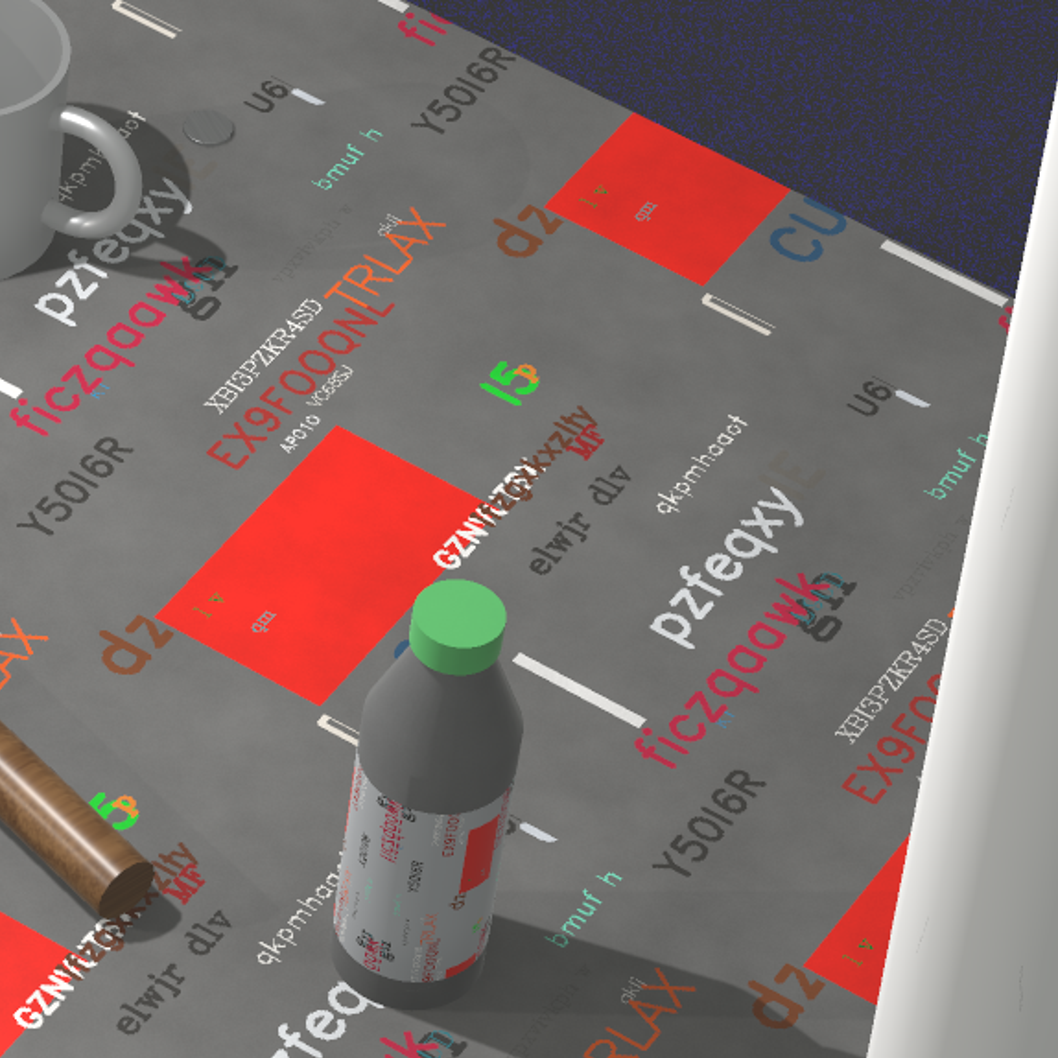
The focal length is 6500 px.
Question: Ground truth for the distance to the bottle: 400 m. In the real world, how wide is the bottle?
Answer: 0.05 m, roughly.

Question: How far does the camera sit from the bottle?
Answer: I think there's been a mix-up: it looks like 2.11 m, not 400 m.

